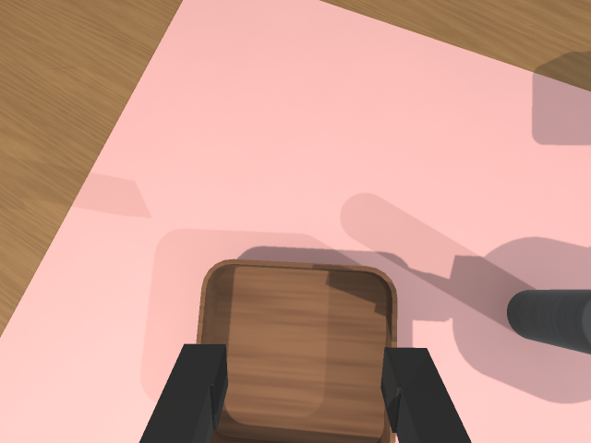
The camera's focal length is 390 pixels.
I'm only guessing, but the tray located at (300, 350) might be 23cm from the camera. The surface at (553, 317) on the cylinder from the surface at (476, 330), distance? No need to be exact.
6cm
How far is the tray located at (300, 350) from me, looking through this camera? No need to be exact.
24cm
